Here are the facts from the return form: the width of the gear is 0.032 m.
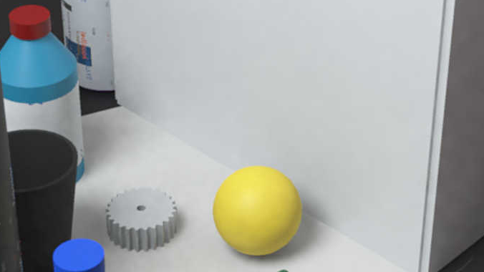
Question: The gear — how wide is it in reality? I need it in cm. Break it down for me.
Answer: Real size ≈ 3.2 cm (from the question)
There's nothing to calculate: the width is 3.2 cm.
